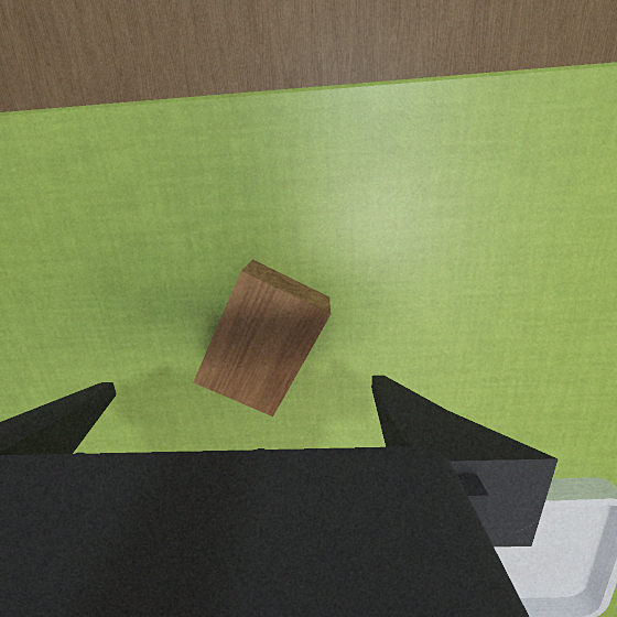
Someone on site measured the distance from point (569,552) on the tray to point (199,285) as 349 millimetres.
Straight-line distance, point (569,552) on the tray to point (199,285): 349 millimetres.
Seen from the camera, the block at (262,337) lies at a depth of 171 millimetres.
